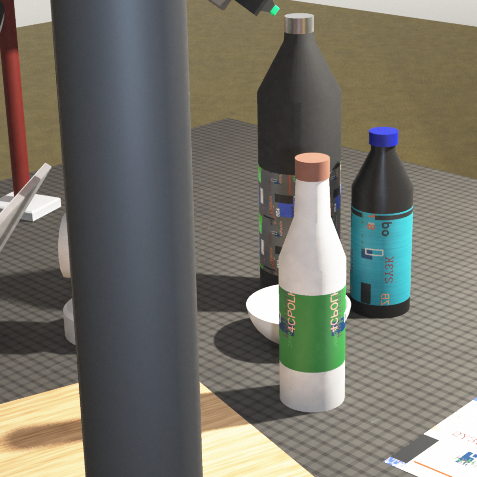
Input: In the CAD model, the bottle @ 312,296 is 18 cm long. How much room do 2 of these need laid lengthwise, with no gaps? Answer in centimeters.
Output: It works out to 36 cm.
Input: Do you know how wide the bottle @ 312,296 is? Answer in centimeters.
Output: 4.5 cm wide.
